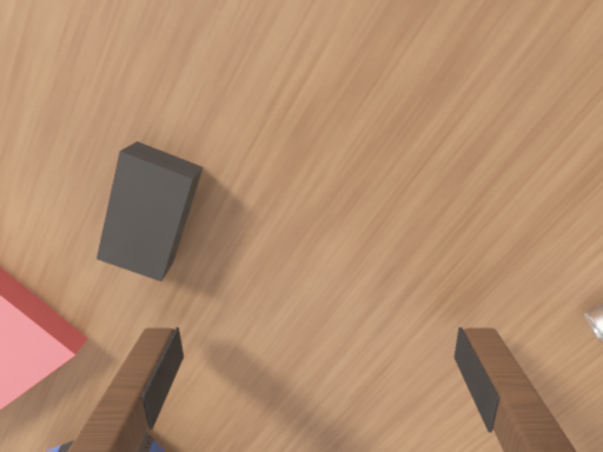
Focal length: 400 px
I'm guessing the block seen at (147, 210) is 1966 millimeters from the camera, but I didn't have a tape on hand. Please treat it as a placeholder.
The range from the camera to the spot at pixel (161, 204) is 120 millimeters.
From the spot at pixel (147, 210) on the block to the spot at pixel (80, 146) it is 31 millimeters.
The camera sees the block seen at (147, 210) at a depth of 121 millimeters.
